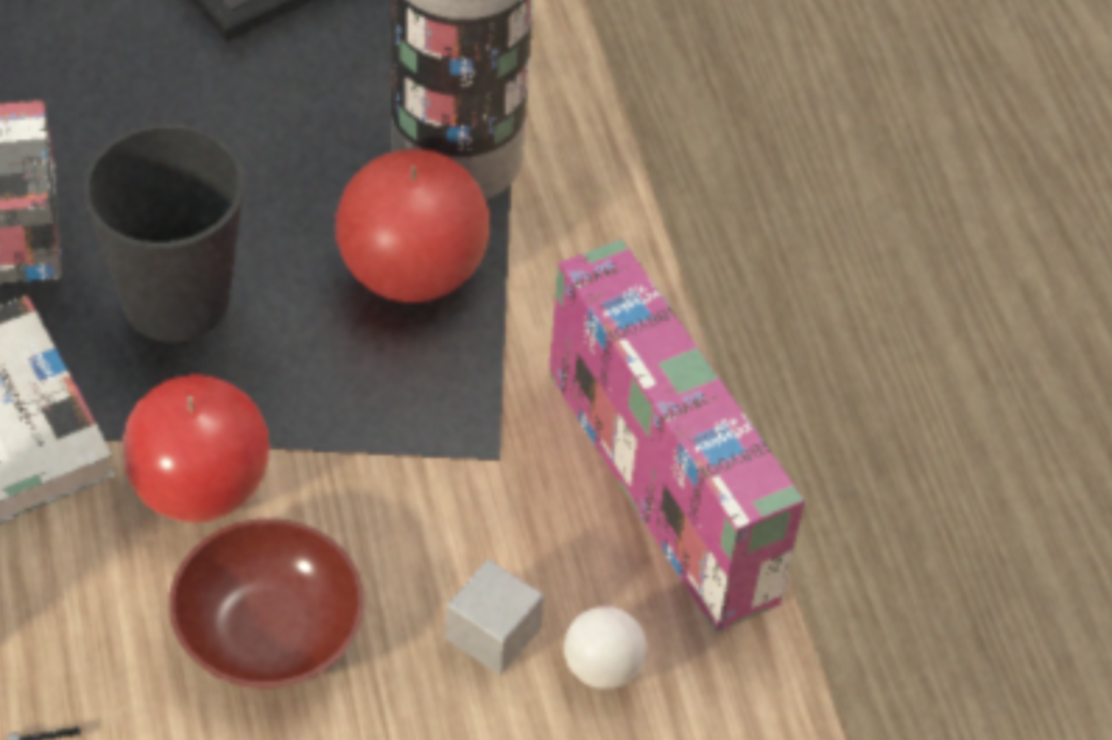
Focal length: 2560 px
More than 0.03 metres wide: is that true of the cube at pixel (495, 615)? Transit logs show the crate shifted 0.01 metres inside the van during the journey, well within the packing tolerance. yes
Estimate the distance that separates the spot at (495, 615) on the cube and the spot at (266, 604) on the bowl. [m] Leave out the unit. 0.12
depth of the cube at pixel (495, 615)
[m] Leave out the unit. 1.25
